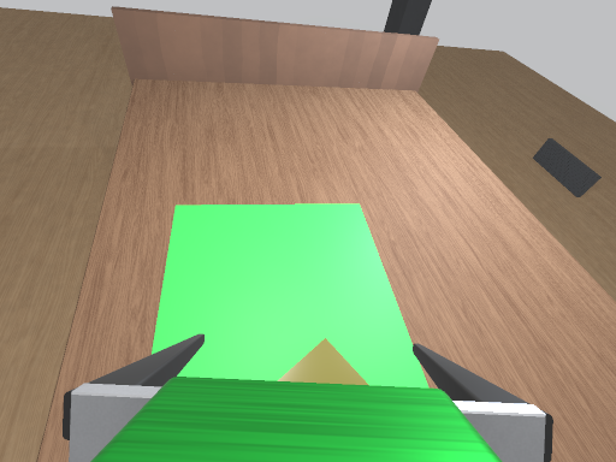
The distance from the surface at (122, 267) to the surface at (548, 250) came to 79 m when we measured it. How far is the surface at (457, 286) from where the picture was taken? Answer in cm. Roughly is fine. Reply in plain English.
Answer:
54 cm from the camera.
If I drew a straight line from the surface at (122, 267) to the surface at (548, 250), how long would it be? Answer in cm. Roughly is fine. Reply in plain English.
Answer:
I think there's been a mix-up: it looks like 79 cm, not 79 m.
